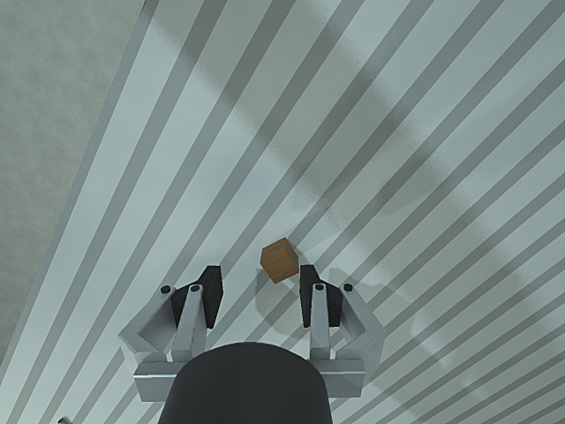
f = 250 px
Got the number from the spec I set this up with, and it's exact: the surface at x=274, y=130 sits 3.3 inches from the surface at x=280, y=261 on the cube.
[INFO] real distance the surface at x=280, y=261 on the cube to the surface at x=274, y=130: 3.3 inches
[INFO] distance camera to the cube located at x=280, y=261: 6.5 inches
